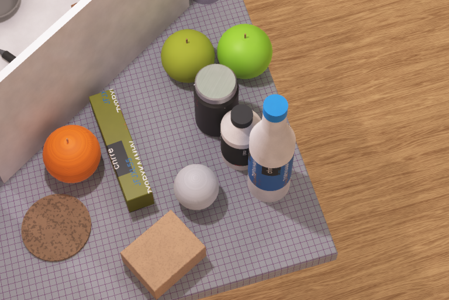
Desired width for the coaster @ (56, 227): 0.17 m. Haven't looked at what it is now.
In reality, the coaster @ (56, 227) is 0.1 m wide.
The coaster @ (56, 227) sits 1.27 m from the camera.
